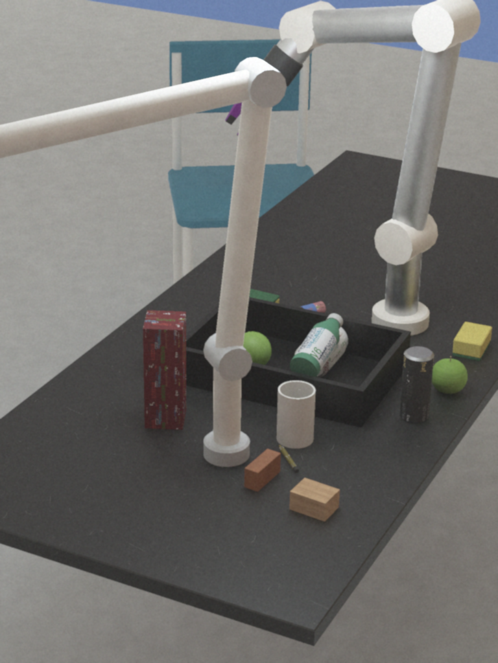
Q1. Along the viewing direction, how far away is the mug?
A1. 2.57 m

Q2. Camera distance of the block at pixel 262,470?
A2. 2.47 m

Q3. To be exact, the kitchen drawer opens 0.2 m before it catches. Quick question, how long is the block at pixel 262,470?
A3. 0.08 m

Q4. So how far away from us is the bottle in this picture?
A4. 2.71 m

